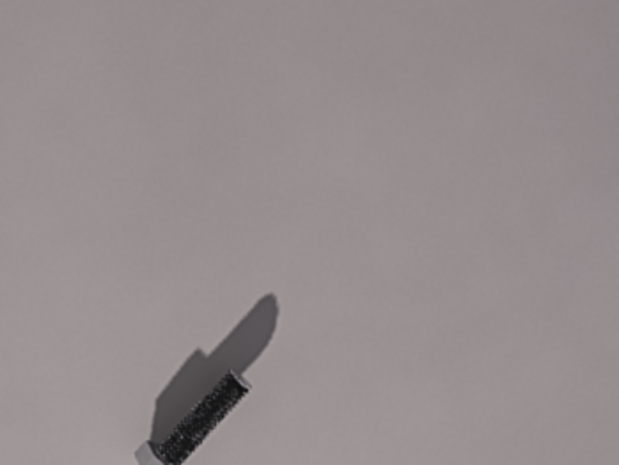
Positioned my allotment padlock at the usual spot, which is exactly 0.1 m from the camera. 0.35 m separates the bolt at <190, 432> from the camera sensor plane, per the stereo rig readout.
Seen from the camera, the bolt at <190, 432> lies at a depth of 0.35 m.
